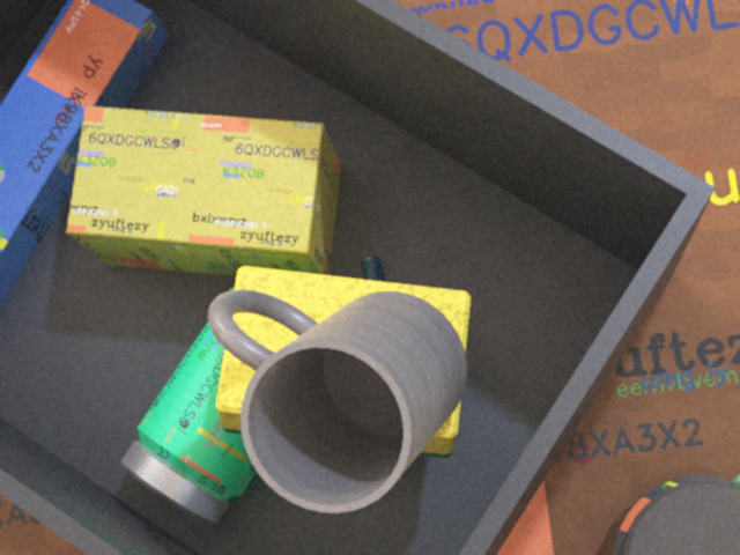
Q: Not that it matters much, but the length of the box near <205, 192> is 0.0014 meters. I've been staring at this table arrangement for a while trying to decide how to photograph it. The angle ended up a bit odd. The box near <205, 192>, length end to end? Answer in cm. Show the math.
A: 0.0014 meters can't be right, so I'll go by the picture.
Distance from the camera: about 74.0 cm
Edge pixels: (74, 184), (336, 203)
Size in pixels = sqrt((336 - 74)^2 + (203 - 184)^2) = 263 px
Focal length: about 1480 px
Real size = distance from the camera * size in pixels / focal length = 74.0 * 263 / 1480 = 13.2 cm
